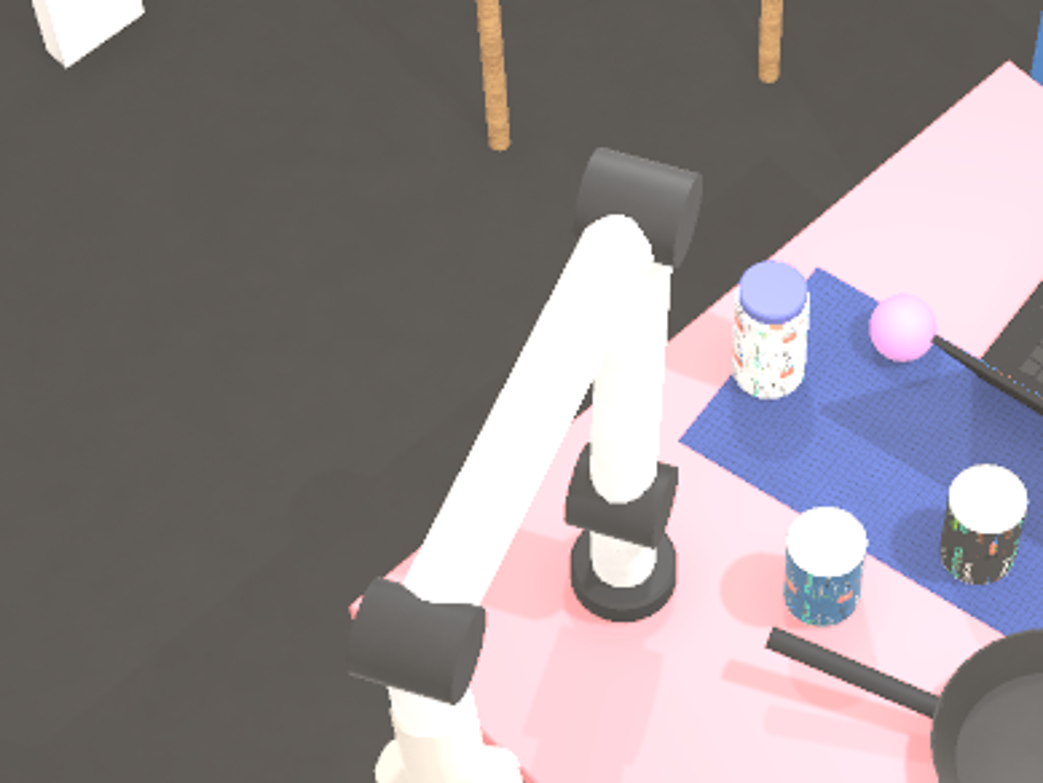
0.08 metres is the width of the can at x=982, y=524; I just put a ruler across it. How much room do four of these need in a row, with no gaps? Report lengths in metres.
0.32 metres

